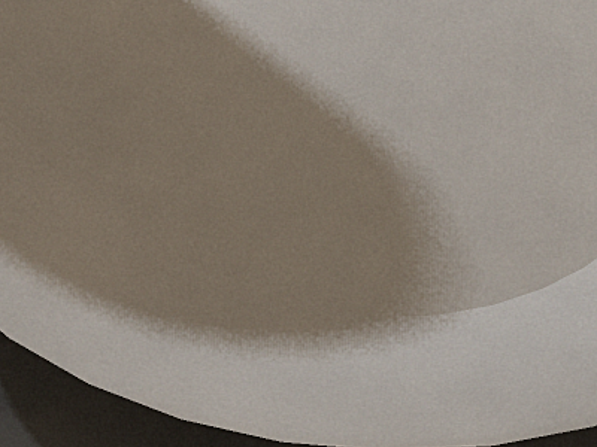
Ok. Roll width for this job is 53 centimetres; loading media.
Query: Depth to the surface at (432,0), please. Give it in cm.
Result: about 65.4 centimetres
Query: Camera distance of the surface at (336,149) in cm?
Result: about 62 centimetres
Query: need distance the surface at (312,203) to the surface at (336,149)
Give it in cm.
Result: about 1.7 centimetres
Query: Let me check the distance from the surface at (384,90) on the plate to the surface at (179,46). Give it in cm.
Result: about 4.8 centimetres
